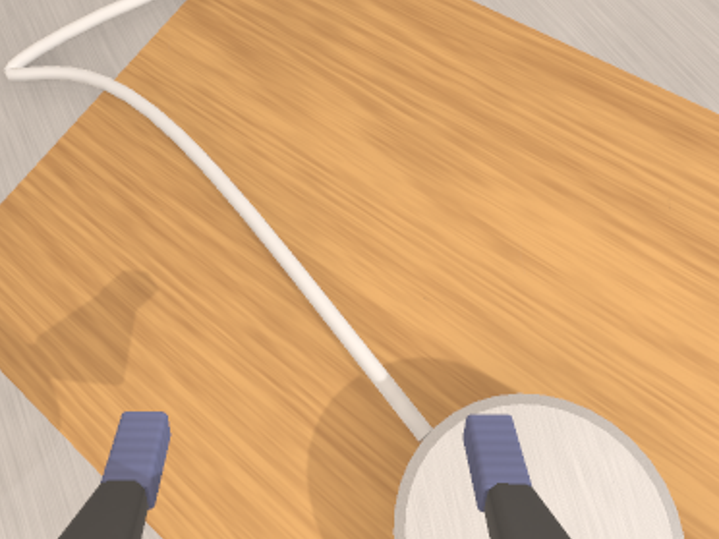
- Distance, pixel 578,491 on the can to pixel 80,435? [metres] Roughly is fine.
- 0.19 metres
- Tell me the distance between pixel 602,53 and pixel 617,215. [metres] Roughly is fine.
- 0.08 metres
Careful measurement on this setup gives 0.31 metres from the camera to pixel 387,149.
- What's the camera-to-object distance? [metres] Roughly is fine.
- 0.31 metres
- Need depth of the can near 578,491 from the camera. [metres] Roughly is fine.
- 0.22 metres
